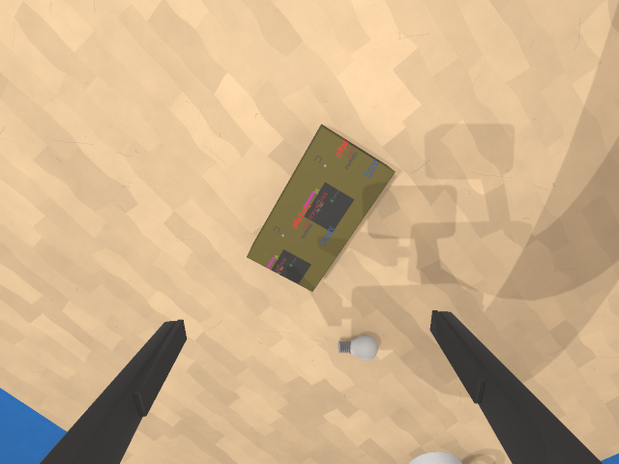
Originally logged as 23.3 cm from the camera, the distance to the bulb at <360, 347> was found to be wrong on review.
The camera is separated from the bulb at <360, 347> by 30.6 cm.
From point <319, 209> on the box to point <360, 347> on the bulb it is 14.8 cm.
